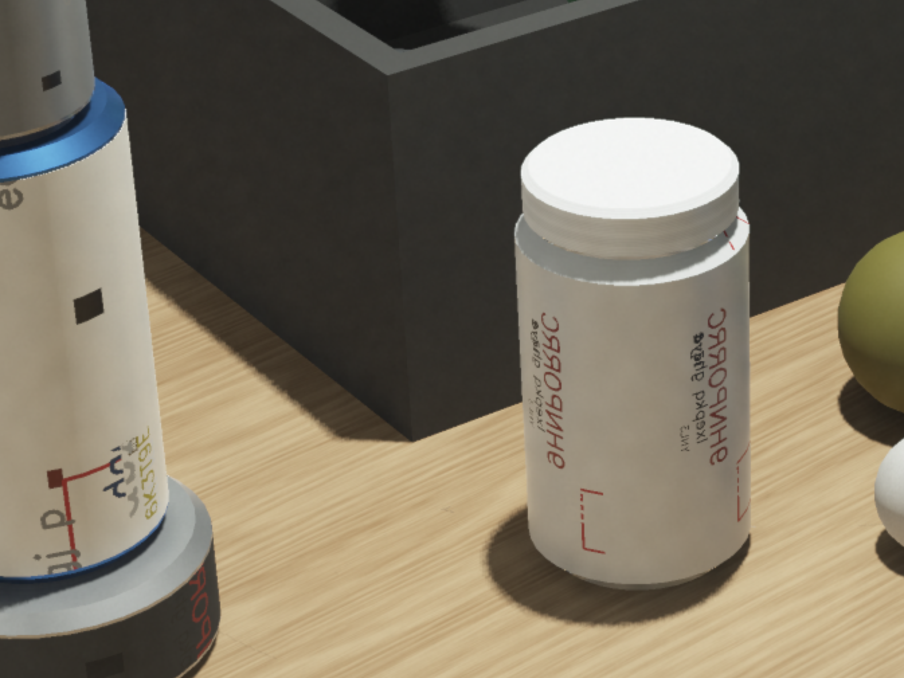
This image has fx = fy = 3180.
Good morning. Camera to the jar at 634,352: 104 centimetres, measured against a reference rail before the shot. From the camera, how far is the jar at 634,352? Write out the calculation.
Depth ~ 104.0 cm (given)
Answer: 104.0 cm
